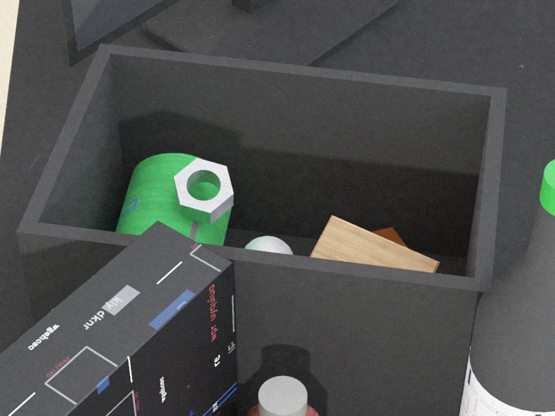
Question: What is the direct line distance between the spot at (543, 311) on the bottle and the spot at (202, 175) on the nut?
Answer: Roughly 313 mm.

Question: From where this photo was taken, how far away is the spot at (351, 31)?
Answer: Roughly 1257 mm.

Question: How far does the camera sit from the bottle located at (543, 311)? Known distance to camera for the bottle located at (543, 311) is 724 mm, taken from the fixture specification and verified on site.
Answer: 724 mm.

